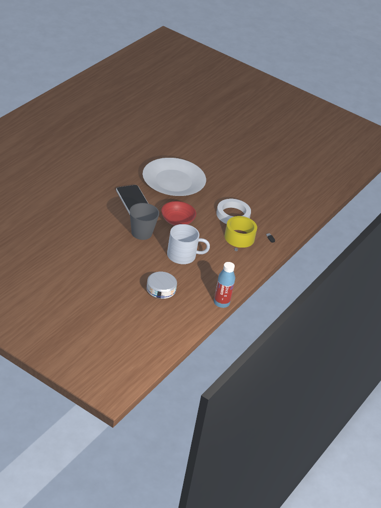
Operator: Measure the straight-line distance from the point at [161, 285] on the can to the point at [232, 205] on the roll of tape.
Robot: 0.49 m
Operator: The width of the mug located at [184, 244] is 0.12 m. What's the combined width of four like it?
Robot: 0.48 m
